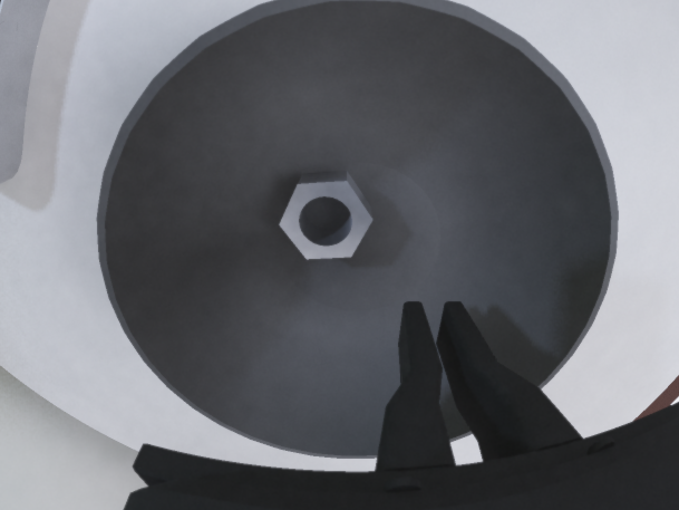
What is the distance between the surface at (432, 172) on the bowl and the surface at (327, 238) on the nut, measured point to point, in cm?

4.2 cm

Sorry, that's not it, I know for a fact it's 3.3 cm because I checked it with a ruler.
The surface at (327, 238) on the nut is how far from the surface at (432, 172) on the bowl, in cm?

3.3 cm

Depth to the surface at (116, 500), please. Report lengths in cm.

15.8 cm

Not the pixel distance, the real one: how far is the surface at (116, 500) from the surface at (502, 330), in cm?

28.6 cm

